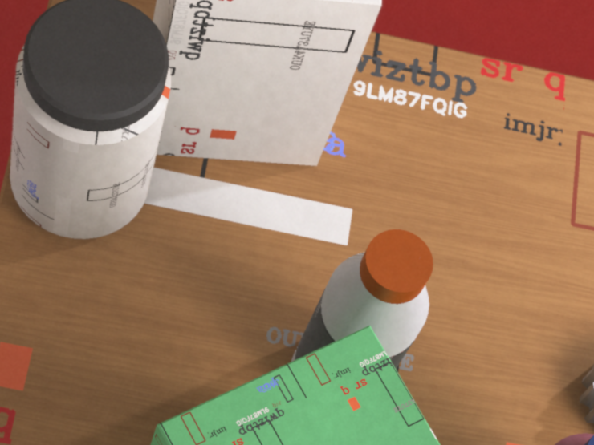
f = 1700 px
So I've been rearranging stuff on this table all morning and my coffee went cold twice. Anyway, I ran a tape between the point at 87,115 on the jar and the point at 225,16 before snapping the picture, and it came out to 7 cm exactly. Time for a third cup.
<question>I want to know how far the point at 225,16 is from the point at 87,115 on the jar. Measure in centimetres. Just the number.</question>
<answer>7</answer>
